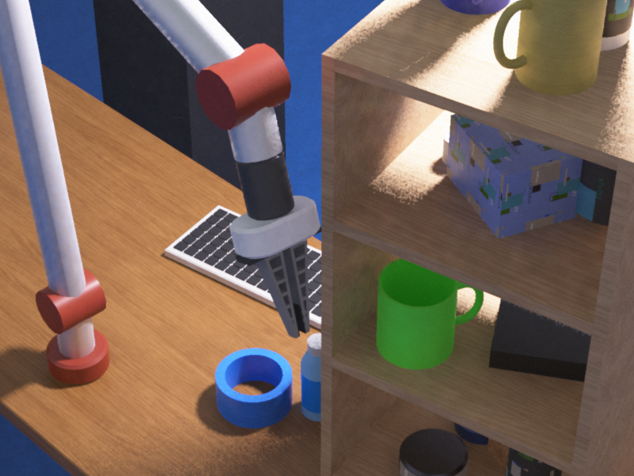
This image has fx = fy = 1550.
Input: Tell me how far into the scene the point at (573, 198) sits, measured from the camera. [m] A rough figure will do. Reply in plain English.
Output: I'd say 1.6 metres.
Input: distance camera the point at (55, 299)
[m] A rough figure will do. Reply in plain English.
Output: Maybe 2 metres.
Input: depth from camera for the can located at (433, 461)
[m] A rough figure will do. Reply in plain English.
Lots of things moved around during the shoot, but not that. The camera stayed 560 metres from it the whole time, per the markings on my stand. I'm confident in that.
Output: That 560 metres doesn't fit this picture. I'd estimate 1.9 metres.
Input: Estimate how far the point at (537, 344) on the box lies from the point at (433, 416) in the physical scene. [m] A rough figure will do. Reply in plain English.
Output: I'd say 0.3 metres.
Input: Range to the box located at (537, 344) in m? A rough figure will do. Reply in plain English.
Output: Roughly 1.8 metres.
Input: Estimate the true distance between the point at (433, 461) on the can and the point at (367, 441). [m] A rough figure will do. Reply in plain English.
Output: It comes to 0.1 metres.
